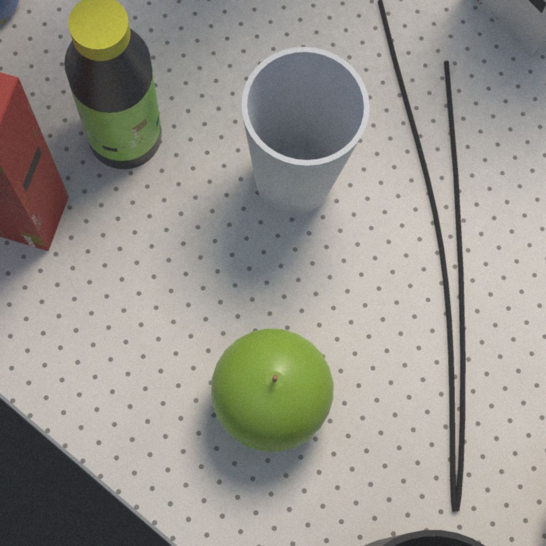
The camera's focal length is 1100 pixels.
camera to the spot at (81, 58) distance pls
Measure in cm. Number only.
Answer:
56.8
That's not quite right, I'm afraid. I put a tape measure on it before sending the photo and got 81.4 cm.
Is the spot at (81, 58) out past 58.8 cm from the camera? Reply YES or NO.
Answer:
YES
